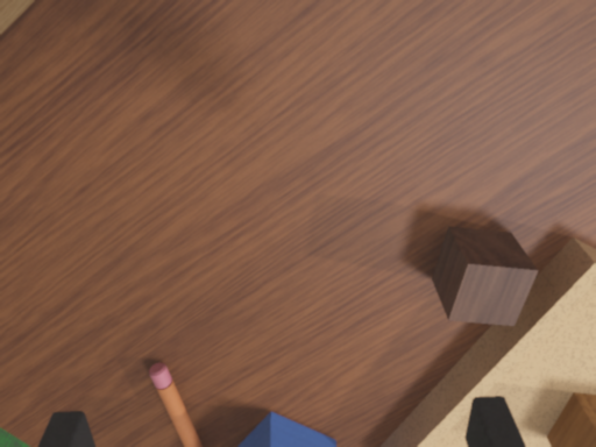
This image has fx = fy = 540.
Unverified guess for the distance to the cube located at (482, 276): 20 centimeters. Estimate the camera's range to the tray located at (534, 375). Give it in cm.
The camera sees the tray located at (534, 375) at a depth of 28 centimeters.

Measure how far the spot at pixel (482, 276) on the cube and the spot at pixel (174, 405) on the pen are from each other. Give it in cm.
As the crow flies, the spot at pixel (482, 276) on the cube to the spot at pixel (174, 405) on the pen is 16.5 centimeters.

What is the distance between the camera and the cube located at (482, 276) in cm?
Along the camera's viewing axis, the cube located at (482, 276) is 21.5 centimeters out.

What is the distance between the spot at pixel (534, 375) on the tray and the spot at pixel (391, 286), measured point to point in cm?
A string stretched from the spot at pixel (534, 375) on the tray to the spot at pixel (391, 286) would measure 9.7 centimeters.

